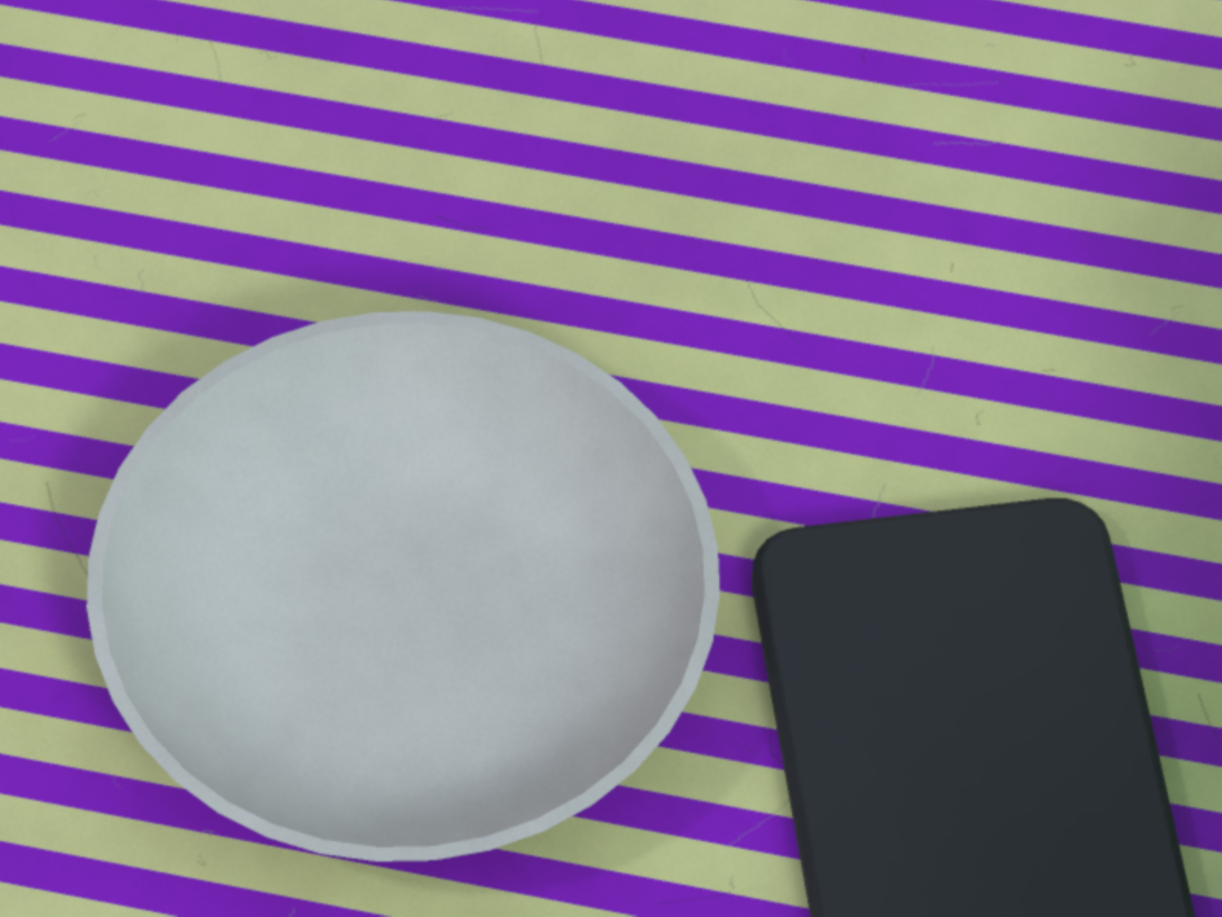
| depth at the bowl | 100.1 centimetres |
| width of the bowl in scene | 12.6 centimetres |
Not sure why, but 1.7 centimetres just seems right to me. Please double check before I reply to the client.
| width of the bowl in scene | 12.6 centimetres |
